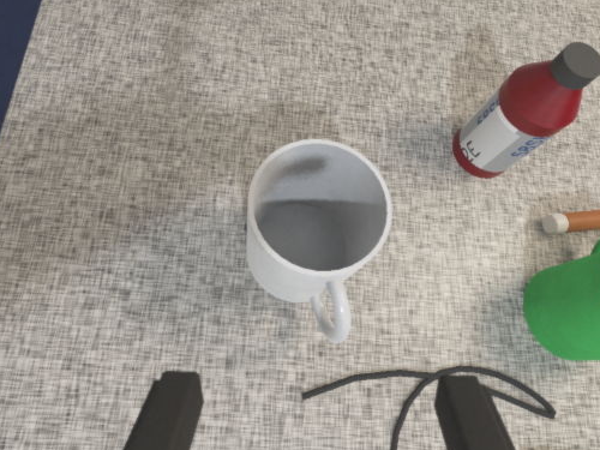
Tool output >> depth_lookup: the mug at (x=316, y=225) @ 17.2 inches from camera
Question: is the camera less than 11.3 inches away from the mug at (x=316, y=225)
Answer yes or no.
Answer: No.

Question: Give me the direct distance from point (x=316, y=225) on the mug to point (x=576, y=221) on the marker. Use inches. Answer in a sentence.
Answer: It comes to 11.3 inches.

